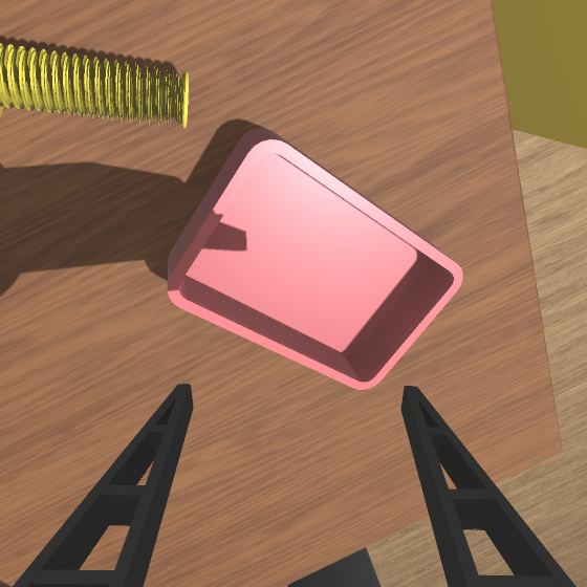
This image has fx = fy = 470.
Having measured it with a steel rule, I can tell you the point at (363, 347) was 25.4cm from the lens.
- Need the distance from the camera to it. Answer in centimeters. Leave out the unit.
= 25.4
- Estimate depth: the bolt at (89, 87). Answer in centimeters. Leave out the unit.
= 15.6
